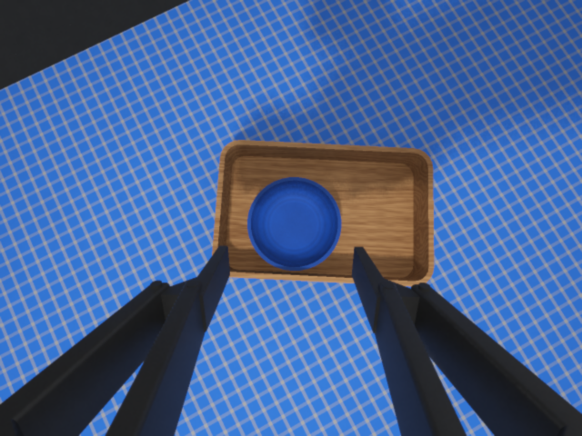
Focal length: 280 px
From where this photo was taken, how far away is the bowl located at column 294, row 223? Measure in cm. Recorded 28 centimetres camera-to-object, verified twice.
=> 28
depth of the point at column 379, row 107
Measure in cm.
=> 30
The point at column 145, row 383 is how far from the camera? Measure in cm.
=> 8
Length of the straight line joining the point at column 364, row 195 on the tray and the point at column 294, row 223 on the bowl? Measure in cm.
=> 8
